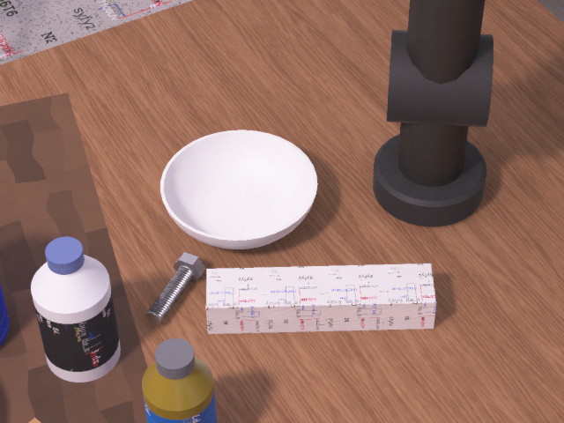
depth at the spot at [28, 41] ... 267.2 cm
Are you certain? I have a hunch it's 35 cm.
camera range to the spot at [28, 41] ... 267.2 cm
